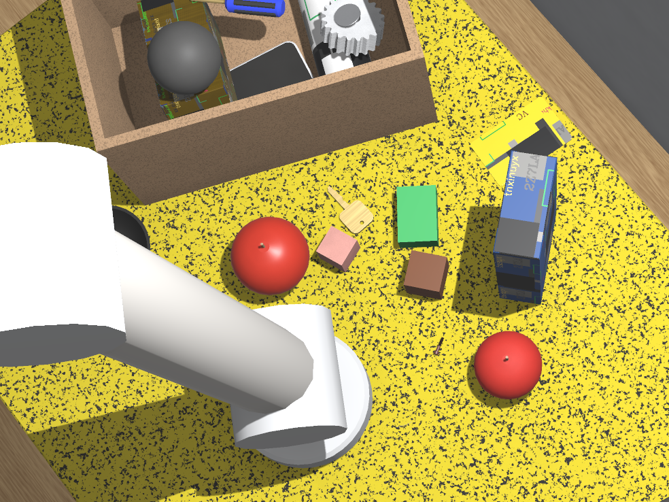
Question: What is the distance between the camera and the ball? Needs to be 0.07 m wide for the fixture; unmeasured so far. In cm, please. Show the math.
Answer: True size ≈ 6.5 cm
Opposite edges: (147, 58), (220, 58)
Apparent size = 220 - 147 = 73 px
Focal length ≈ 1560 px
Depth = focal length × true size / apparent size = 1560 × 6.5 / 73 = 138.9 cm
